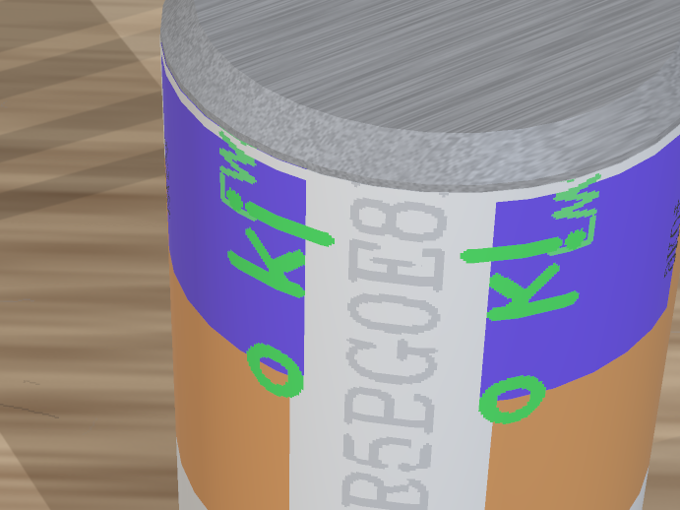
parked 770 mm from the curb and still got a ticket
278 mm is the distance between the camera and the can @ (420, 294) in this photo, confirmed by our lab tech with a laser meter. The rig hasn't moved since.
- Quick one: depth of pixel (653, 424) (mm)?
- about 331 millimeters
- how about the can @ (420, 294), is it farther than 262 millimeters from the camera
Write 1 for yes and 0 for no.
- 1
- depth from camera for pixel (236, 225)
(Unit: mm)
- about 285 millimeters
